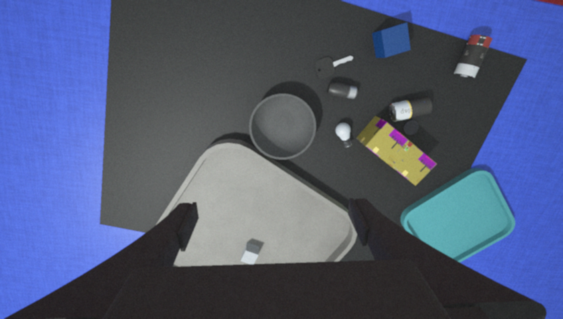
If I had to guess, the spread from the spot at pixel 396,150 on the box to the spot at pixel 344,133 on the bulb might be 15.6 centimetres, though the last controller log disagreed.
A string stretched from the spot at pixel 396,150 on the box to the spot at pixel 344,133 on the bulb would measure 7.4 centimetres.
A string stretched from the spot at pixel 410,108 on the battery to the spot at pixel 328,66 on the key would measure 12.8 centimetres.
